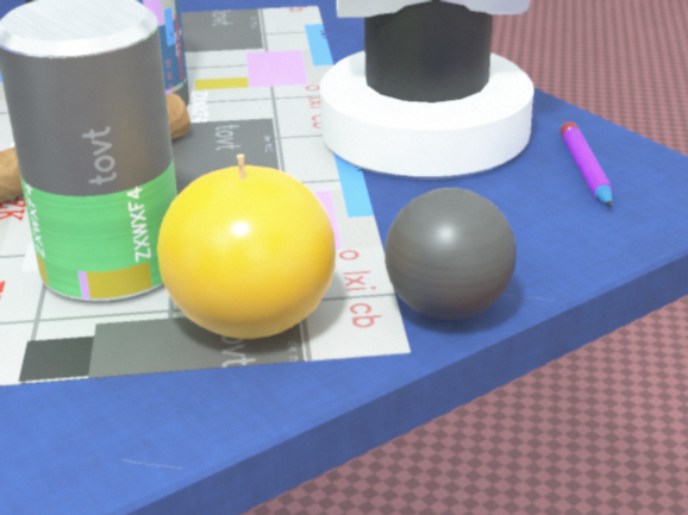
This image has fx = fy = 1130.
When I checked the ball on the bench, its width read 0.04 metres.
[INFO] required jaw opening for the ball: 0.04 metres
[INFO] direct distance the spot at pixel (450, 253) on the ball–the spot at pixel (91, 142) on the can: 0.11 metres
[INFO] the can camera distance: 0.34 metres
